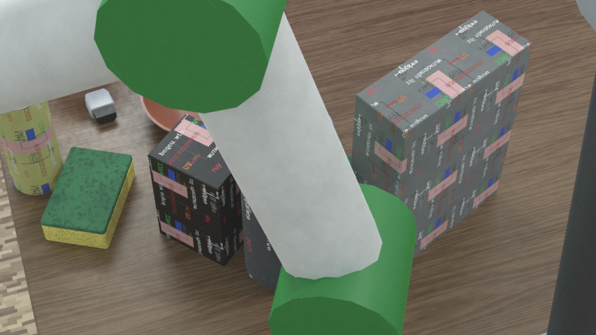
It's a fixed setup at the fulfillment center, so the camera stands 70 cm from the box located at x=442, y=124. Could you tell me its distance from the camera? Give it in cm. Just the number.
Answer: 70
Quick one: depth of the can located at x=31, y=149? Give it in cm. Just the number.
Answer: 79.9
